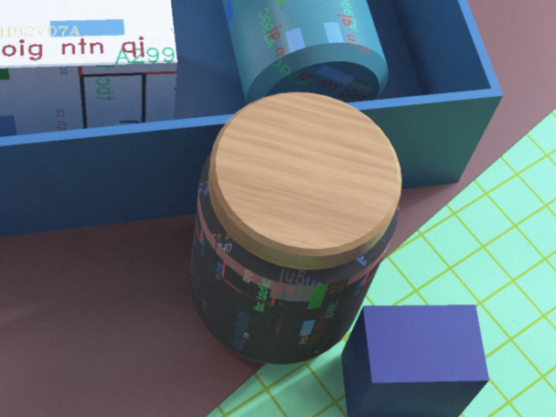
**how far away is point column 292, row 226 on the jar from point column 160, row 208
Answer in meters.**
0.12m.

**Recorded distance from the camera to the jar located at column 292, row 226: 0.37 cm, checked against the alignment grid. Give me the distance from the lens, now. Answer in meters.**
Roughly 0.37m. The 0.37 cm figure must have the wrong number or unit.

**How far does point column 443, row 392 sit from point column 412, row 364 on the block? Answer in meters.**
0.02m.

